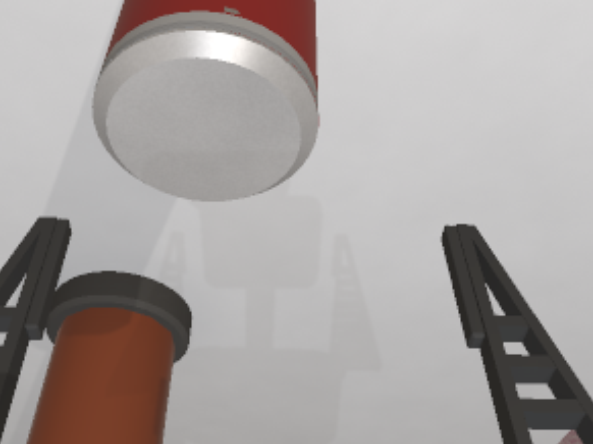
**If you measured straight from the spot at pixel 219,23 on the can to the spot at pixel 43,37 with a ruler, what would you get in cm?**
about 18.3 centimeters

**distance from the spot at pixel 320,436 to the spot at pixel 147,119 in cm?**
about 47.7 centimeters

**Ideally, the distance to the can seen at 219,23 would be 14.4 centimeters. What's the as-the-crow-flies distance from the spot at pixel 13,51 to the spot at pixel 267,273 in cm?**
about 19.5 centimeters

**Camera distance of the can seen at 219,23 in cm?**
about 14.7 centimeters

